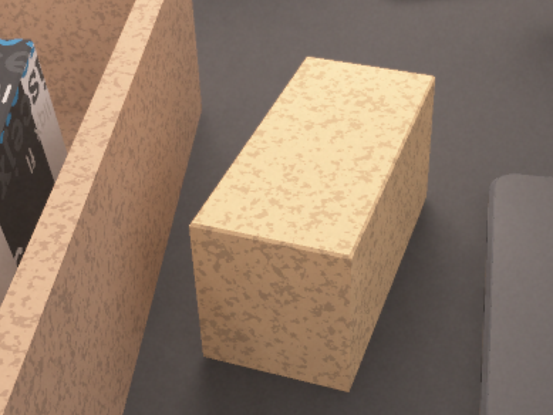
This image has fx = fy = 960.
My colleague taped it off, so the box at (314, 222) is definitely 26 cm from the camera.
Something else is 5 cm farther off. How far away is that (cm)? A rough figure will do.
31
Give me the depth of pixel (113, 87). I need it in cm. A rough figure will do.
28
